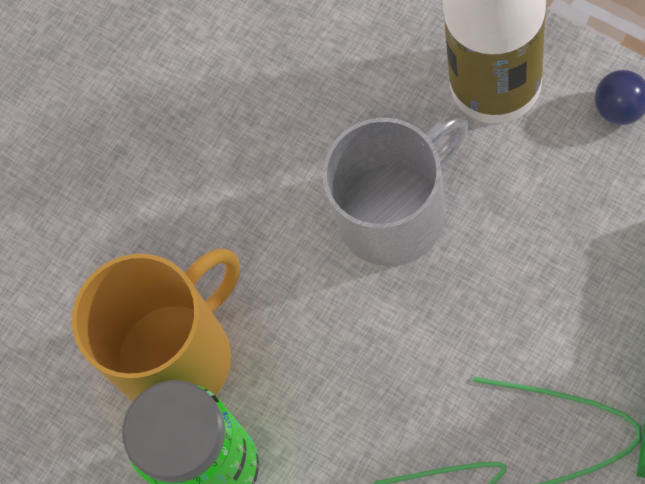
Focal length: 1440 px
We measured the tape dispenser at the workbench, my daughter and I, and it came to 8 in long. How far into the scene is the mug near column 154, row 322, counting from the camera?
The z-distance from the camera to the mug near column 154, row 322 is 41 in.
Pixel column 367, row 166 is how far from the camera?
The range from the camera to pixel column 367, row 166 is 41.5 in.
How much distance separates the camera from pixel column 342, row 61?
In camera coordinates, pixel column 342, row 61 has a depth of 43.2 in.
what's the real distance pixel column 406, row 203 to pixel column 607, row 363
A straight line from pixel column 406, row 203 to pixel column 607, row 363 would be 7.2 in long.
